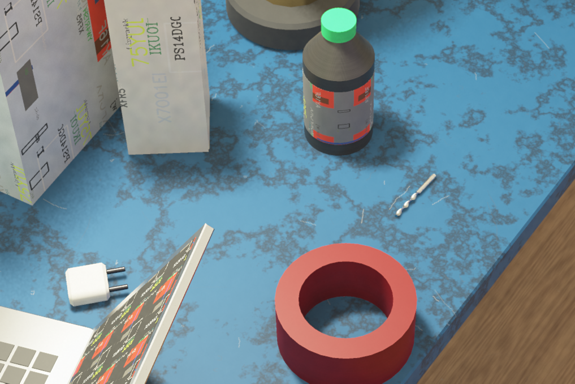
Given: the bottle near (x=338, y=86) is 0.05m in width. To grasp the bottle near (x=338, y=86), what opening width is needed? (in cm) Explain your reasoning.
Actual size ≈ 5.0 cm (your figure)
Answer: 5.0 cm
